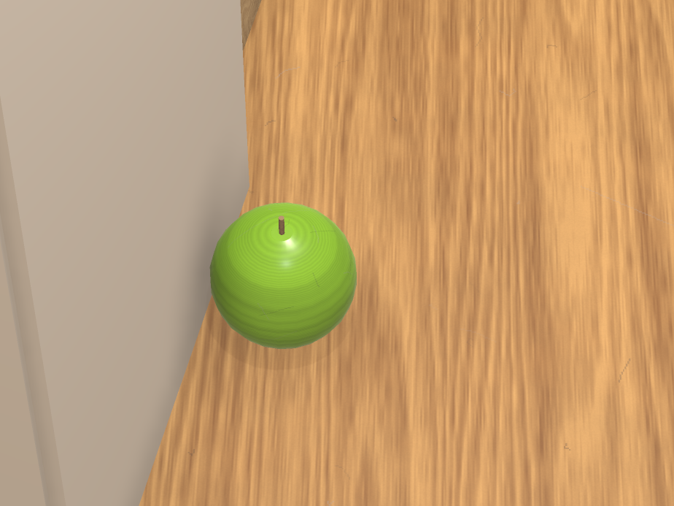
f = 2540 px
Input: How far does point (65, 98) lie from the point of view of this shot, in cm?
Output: 85.7 centimeters
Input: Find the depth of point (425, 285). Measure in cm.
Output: 116.5 centimeters
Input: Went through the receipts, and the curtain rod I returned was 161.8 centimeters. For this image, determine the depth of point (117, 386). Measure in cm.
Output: 101.1 centimeters
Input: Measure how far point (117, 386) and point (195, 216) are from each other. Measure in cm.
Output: 11.2 centimeters
